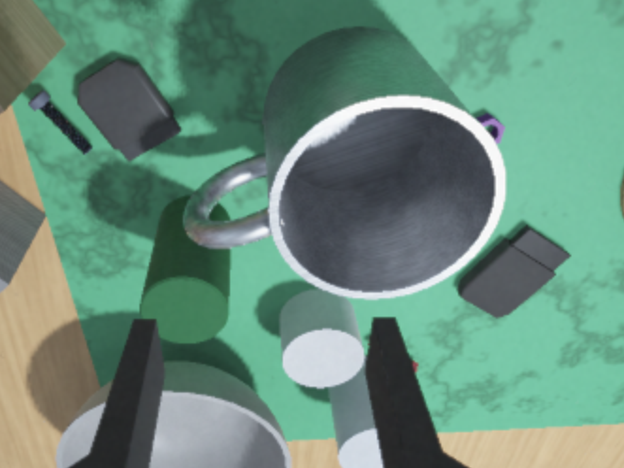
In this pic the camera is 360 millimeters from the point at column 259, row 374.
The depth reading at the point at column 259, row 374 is 360 millimeters.
